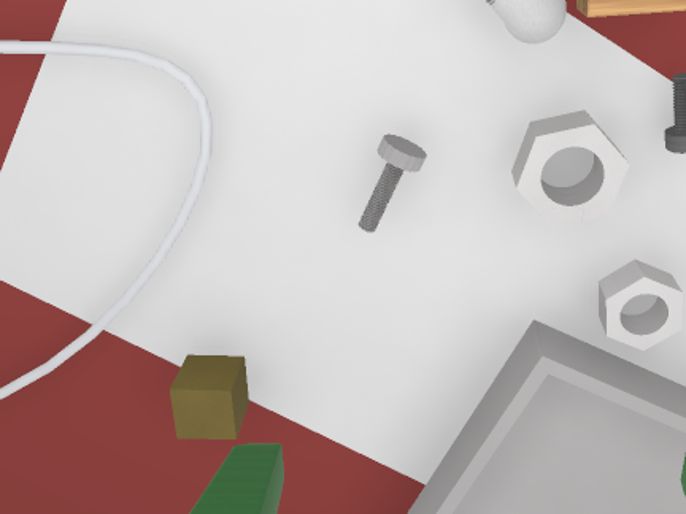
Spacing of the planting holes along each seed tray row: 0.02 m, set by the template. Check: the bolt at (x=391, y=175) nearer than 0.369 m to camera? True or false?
true
